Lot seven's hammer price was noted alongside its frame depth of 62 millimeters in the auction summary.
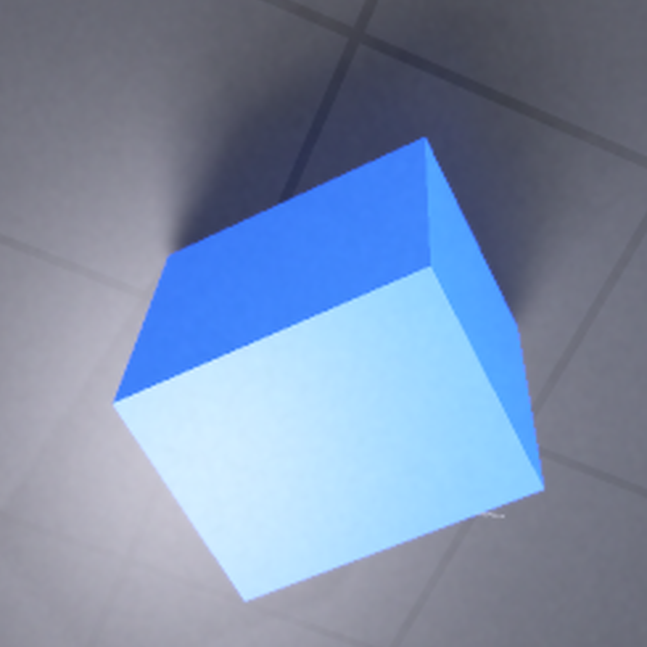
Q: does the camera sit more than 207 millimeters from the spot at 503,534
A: Yep
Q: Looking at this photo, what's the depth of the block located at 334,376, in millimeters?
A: 178 millimeters
